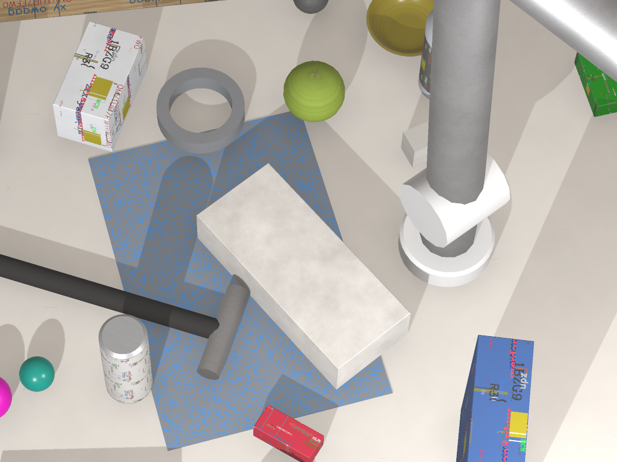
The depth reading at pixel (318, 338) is 2.4 metres.
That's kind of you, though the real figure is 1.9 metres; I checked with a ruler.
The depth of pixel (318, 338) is 1.9 metres.
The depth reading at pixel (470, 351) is 1.95 metres.
